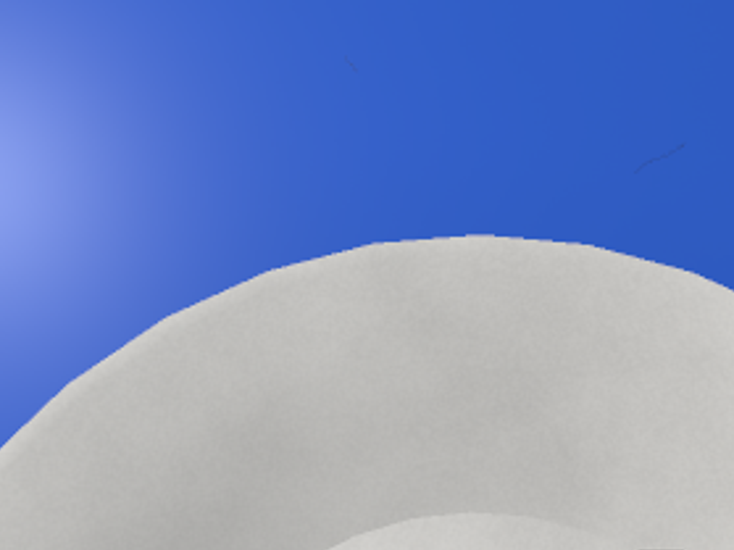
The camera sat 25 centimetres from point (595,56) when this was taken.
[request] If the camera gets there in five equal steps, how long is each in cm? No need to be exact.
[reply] 5 centimetres.
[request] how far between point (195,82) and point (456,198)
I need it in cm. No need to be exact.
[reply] About 7 centimetres.
